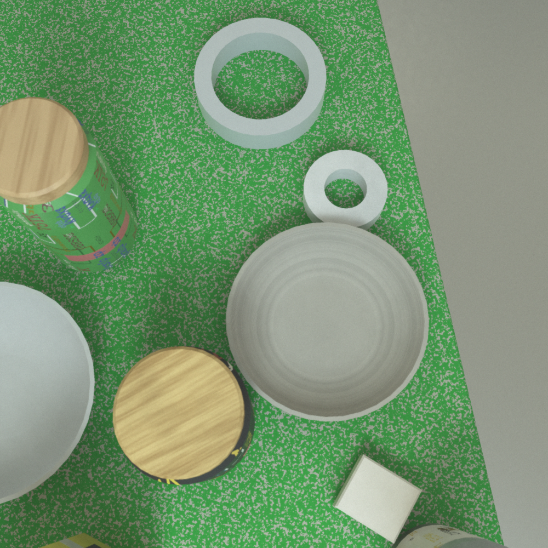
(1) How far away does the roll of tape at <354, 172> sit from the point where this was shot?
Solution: 53.3 cm
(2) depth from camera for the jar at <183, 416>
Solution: 39.4 cm
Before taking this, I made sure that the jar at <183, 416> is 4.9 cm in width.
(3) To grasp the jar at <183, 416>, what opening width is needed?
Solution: 4.9 cm
